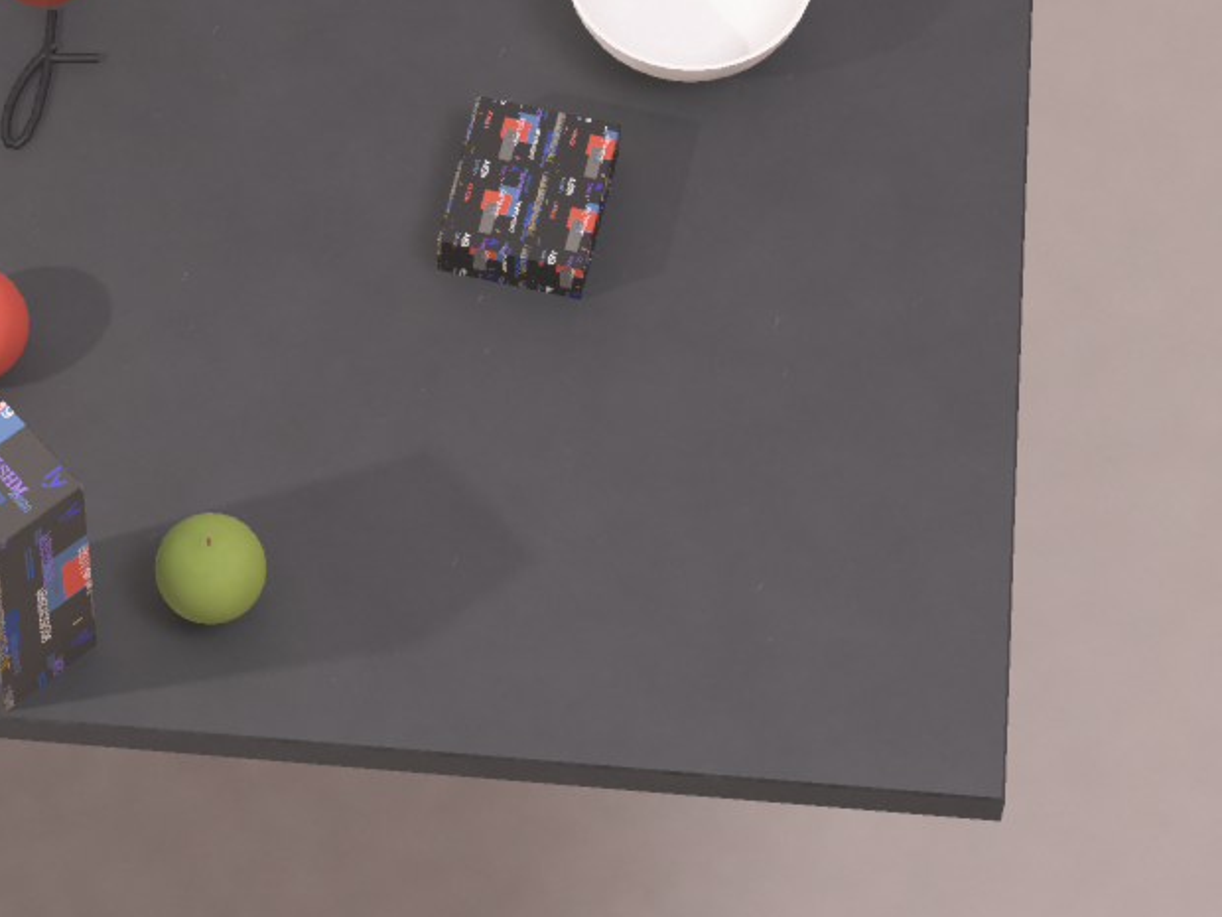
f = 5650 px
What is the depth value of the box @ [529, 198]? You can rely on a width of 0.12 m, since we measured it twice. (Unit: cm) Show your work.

Physical span = 12.0 cm (from the question)
Edges: (455, 178), (602, 216)
Apparent span = sqrt((602 - 455)^2 + (216 - 178)^2) = 152 px
Depth = focal length * physical span / apparent span = 5650 * 12.0 / 152 = 446.1 cm
